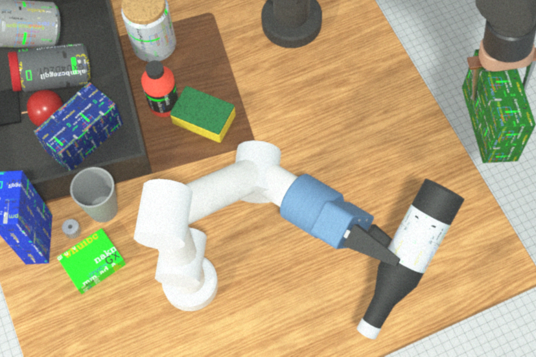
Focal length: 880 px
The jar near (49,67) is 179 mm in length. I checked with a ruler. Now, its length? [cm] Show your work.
Actual size ≈ 17.9 cm (your figure)
No estimate is needed, so the answer is 17.9 cm.
